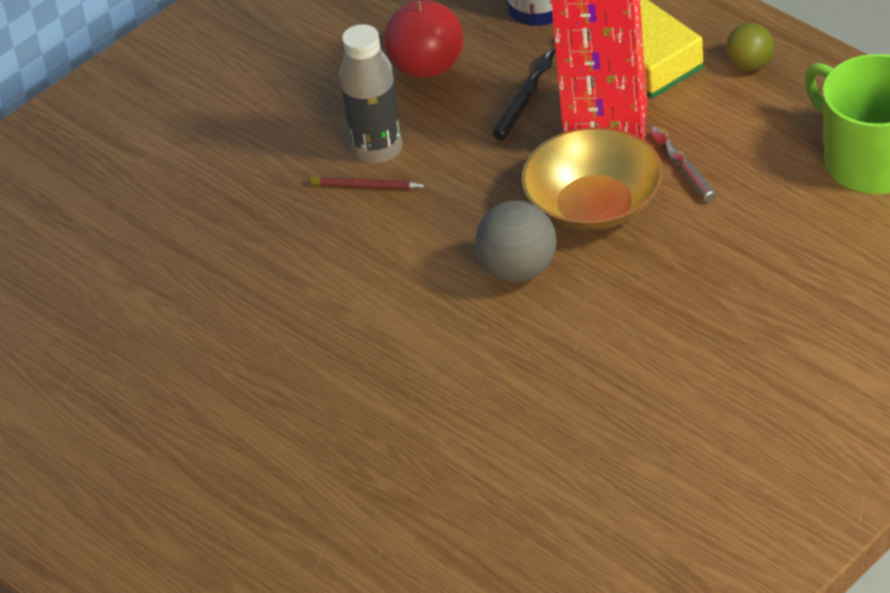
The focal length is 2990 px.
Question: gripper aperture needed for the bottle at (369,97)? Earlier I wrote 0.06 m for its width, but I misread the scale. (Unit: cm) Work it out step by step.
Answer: Distance from the camera: about 252.7 cm
Endpoints: (344, 97), (395, 89)
Size in pixels = sqrt((395 - 344)^2 + (97 - 89)^2) = 52 px
True size = distance from the camera * size in pixels / focal length = 252.7 * 52 / 2990 = 4.4 cm
